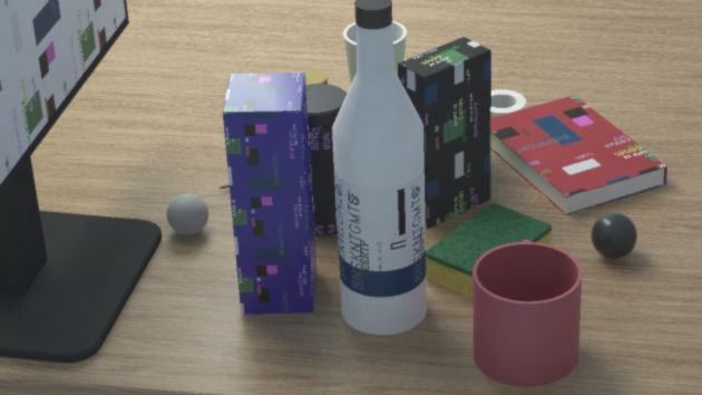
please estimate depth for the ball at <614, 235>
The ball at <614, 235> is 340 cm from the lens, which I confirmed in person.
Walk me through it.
Distance = 340.0 cm (from the question)
No estimate is needed, so the answer is 340.0 cm.
